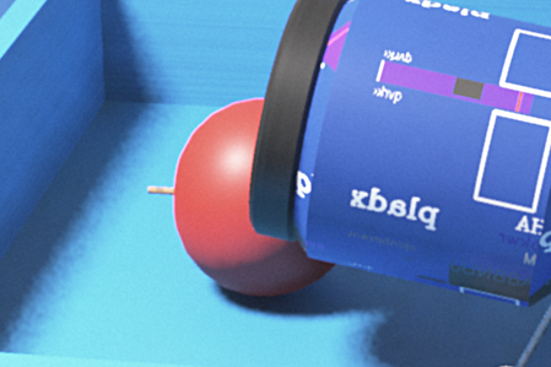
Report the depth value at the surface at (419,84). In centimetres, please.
77.5 centimeters

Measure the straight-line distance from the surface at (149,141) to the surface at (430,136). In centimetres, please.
27.1 centimeters

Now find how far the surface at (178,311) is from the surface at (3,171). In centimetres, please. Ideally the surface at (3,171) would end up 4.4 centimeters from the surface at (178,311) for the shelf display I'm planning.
8.8 centimeters

